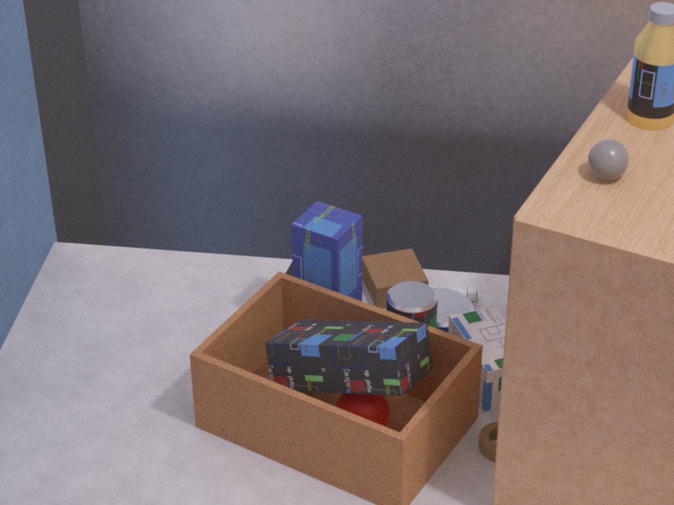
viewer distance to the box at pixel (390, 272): 209 cm
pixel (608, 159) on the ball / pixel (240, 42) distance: 93 cm
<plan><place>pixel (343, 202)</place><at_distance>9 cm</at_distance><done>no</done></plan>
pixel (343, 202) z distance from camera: 248 cm
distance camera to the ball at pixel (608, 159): 154 cm
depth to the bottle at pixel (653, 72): 160 cm
